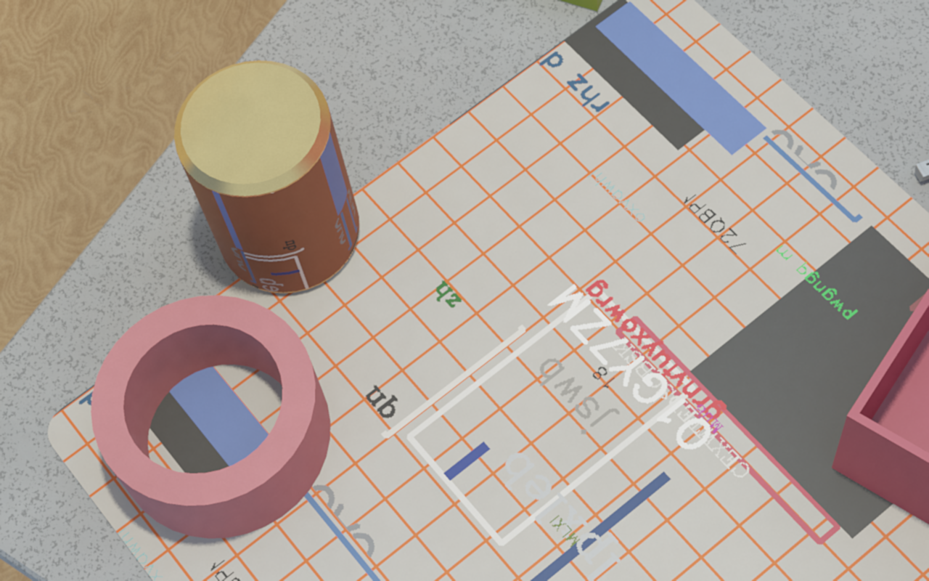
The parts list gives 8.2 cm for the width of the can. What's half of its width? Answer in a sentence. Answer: It works out to 4.1 cm.
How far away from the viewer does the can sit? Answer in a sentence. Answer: That's 93.2 cm.
